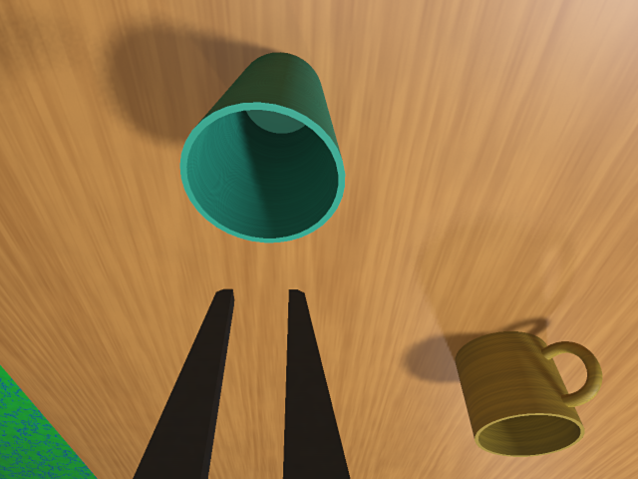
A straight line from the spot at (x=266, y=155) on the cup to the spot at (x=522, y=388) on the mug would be 29 cm long.
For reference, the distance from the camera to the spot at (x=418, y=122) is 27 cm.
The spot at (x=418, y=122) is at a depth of 27 cm.
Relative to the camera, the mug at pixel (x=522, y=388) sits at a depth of 36.9 cm.
